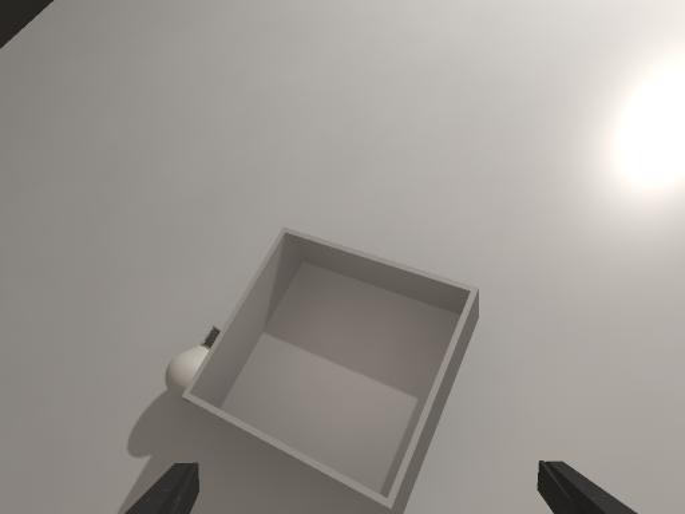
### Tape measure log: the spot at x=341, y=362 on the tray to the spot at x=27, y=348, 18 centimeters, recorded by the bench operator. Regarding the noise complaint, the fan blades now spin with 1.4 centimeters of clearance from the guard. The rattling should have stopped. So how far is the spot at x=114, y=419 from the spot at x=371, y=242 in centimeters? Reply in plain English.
The 3D distance between the spot at x=114, y=419 and the spot at x=371, y=242 comes to 15 centimeters.

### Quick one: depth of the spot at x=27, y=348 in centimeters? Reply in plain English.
The camera is separated from the spot at x=27, y=348 by 27 centimeters.

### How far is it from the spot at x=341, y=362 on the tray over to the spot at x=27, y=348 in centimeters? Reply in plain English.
The straight-line distance between the spot at x=341, y=362 on the tray and the spot at x=27, y=348 is 18 centimeters.

